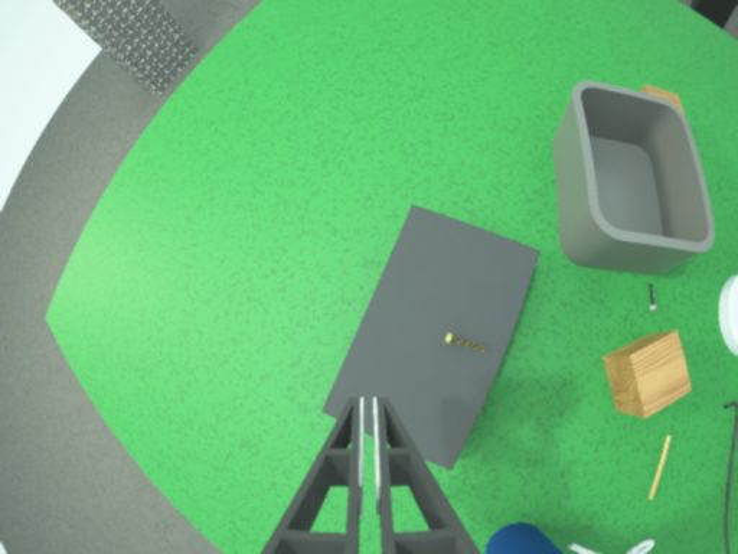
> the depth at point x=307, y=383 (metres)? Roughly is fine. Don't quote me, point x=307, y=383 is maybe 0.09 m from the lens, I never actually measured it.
Approx. 0.3 m.
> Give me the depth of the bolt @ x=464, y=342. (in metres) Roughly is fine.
Approx. 0.24 m.
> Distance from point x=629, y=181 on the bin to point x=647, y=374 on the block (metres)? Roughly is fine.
Approx. 0.2 m.
